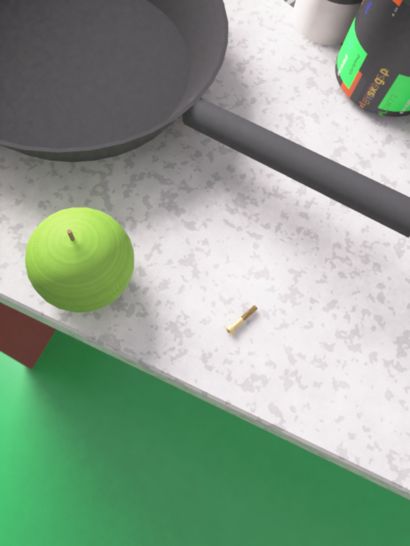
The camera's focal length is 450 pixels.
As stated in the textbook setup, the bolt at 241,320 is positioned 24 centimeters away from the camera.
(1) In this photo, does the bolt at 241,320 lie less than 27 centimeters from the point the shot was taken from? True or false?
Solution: true
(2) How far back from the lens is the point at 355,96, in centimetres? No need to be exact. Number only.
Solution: 30
